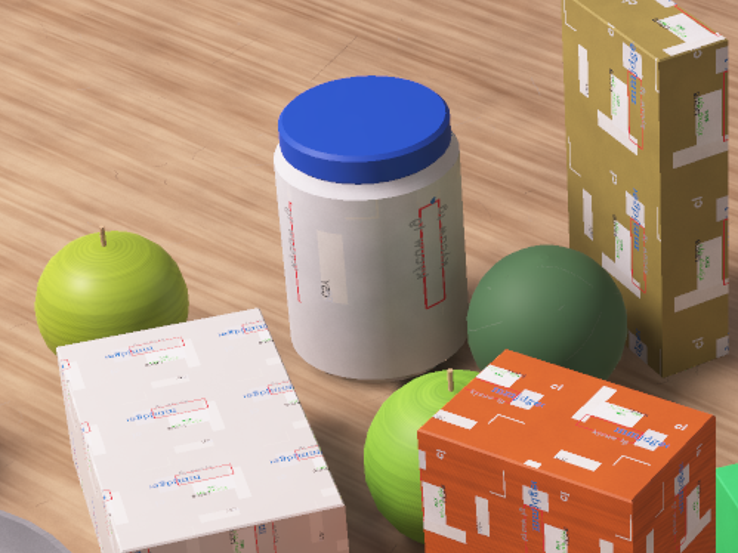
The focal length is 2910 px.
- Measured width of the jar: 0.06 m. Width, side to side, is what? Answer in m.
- 0.06 meters
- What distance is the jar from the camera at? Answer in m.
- 0.95 meters
